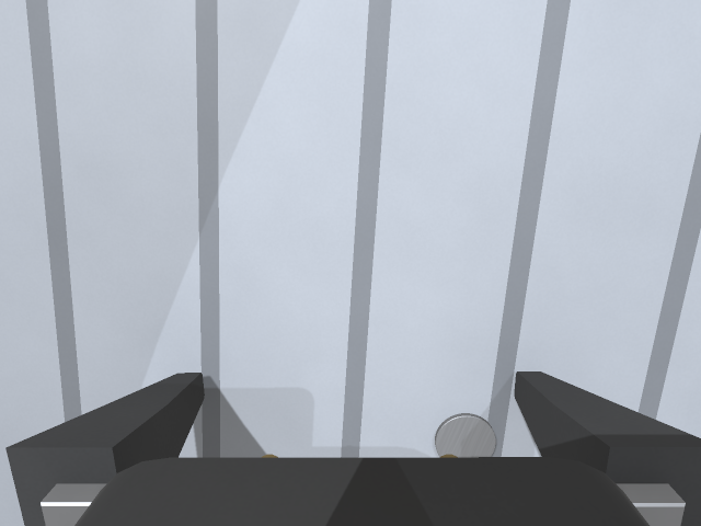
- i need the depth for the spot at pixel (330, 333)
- 14.2 cm
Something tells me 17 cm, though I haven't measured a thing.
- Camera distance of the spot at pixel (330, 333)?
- 14.2 cm
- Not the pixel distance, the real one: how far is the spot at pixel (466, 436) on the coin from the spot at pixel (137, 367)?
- 11 cm
